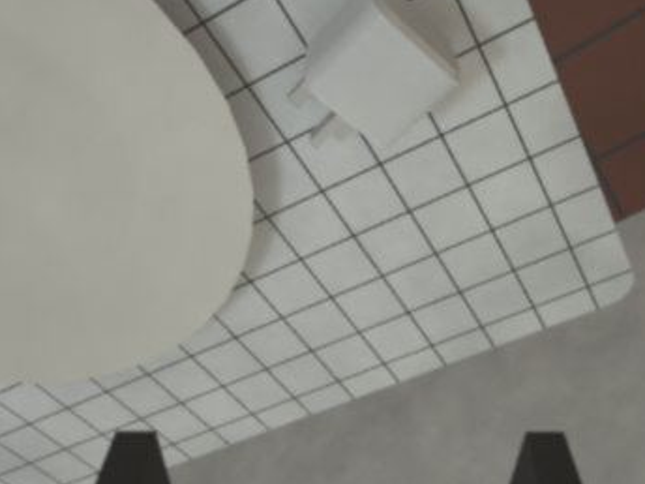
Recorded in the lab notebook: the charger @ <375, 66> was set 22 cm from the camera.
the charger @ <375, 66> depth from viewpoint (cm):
22
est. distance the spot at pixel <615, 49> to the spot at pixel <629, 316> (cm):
46
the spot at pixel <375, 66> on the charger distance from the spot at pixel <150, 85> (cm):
9
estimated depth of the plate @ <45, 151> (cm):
29
